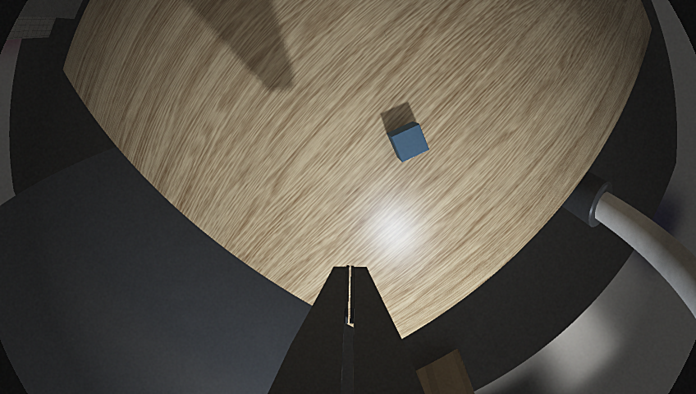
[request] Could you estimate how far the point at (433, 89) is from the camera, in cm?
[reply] 19.9 cm
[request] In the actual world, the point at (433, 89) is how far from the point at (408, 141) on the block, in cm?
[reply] 6.2 cm
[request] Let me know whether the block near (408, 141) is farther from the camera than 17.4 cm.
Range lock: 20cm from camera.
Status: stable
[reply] yes
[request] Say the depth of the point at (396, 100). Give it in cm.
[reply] 20.6 cm
